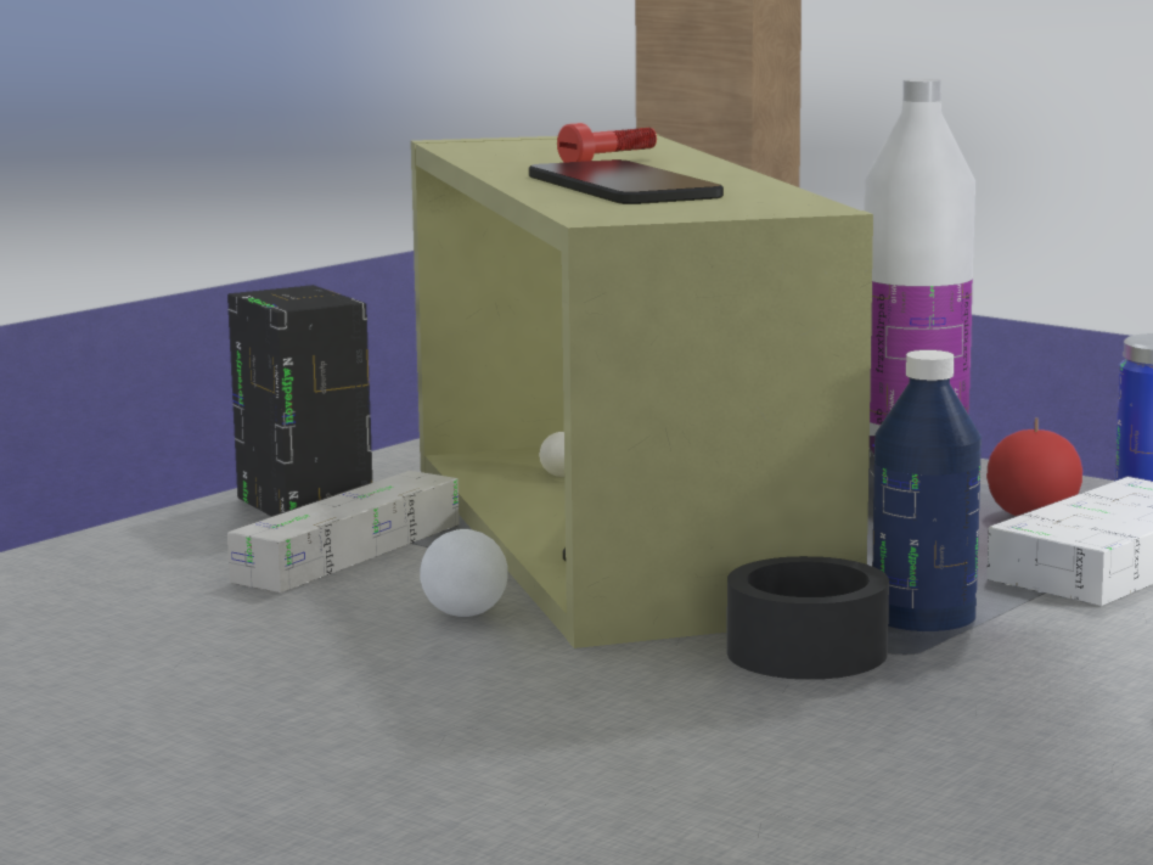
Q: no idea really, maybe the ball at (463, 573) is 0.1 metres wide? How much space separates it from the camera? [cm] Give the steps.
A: Physical span ≈ 5.5 cm
Opposite edges: (433, 603), (494, 542)
Apparent span = √((494 − 433)² + (603 − 542)²) = 86 px
Focal length ≈ 2390 px
Distance = focal length × physical span ÷ apparent span = 2390 × 5.5 ÷ 86 = 152.8 cm
